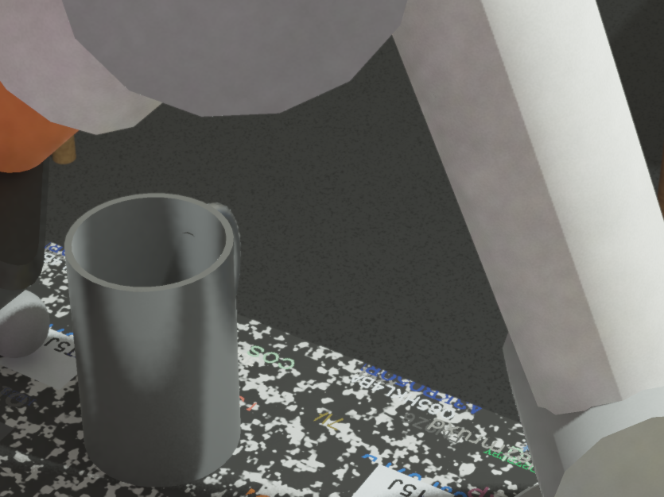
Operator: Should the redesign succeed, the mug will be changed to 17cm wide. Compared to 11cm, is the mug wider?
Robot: No.
